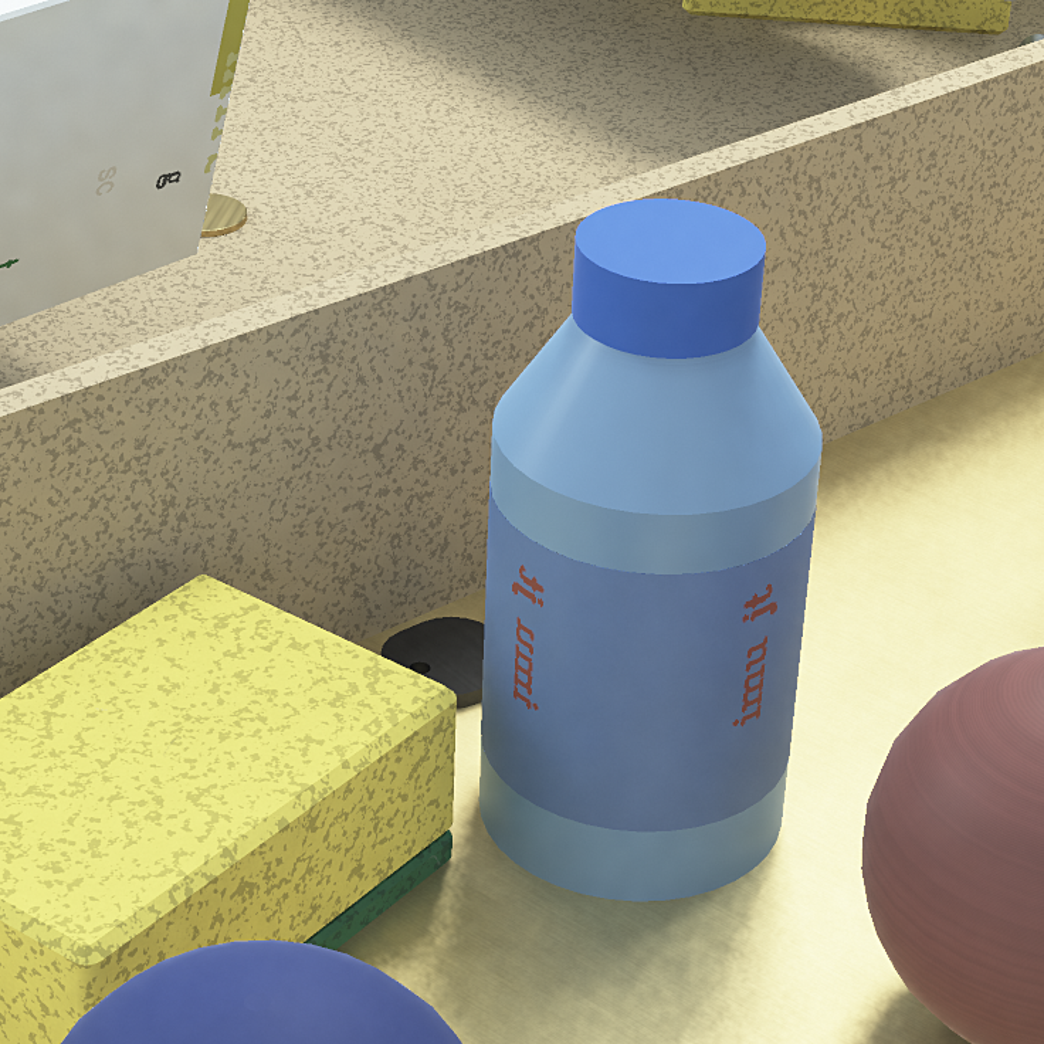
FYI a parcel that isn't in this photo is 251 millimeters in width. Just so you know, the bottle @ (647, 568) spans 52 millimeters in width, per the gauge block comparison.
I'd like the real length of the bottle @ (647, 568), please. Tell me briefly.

It's 118 millimeters long.

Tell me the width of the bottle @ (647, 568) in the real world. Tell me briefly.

52 millimeters

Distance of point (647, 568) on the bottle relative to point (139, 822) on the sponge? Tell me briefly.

Straight line: 88 millimeters.

